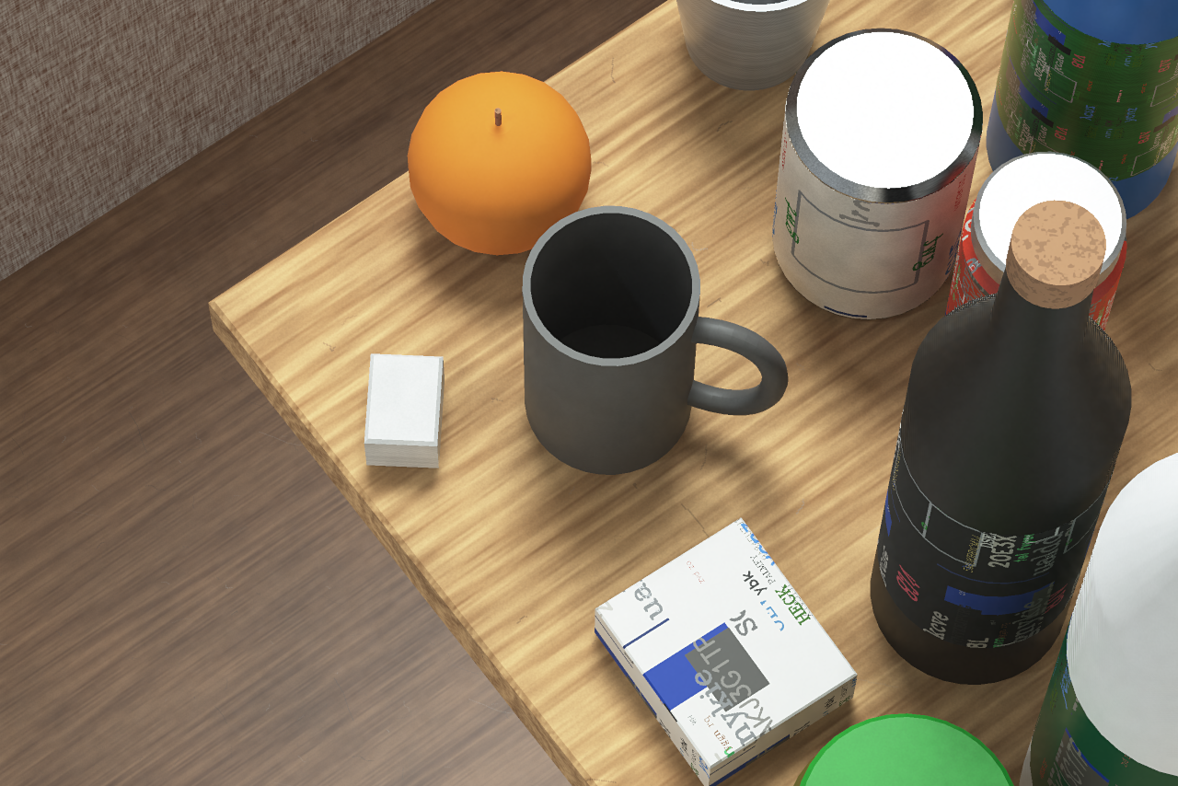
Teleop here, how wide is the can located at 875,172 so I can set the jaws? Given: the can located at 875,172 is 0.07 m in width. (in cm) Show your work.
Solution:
True size = 7.0 cm, as given
There's nothing to calculate: the width is 7.0 cm.
